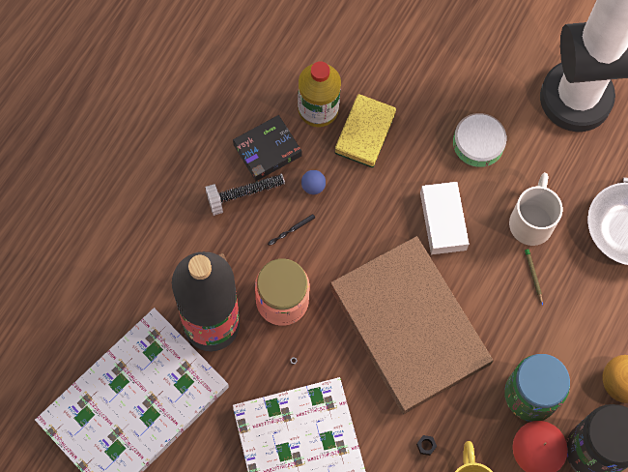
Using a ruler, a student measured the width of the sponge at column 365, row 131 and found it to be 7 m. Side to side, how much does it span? That 7 m doesn't fit this picture. I'd estimate 7 centimeters.
